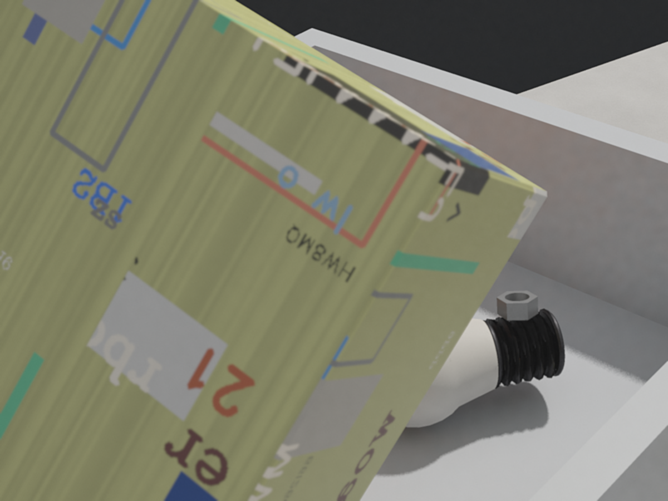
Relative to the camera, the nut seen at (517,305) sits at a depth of 17.9 in.
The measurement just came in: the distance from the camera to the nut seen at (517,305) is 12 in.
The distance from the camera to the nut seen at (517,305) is 12 in.
